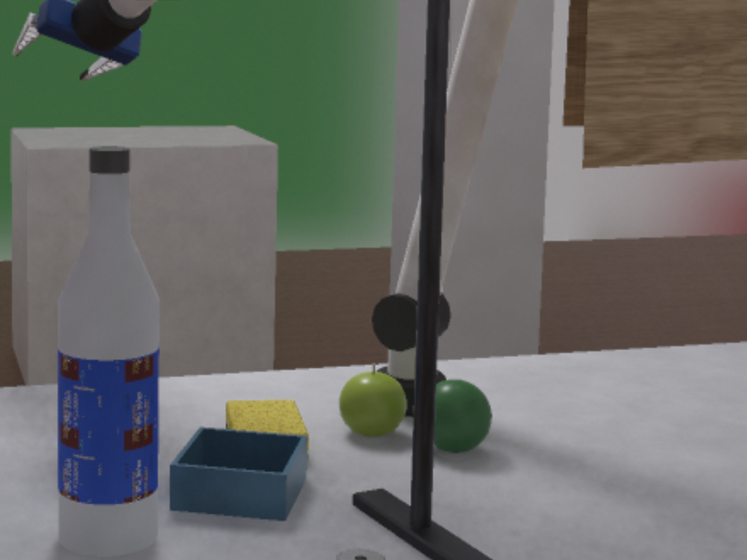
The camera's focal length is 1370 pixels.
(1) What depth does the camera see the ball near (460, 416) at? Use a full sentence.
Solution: The depth of the ball near (460, 416) is 48.2 inches.
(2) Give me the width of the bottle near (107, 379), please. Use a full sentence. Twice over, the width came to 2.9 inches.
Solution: For the bottle near (107, 379), the width is 2.9 inches.
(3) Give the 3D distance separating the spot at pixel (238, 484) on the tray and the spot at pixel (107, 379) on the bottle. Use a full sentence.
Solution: The Euclidean distance from the spot at pixel (238, 484) on the tray to the spot at pixel (107, 379) on the bottle measures 6.5 inches.
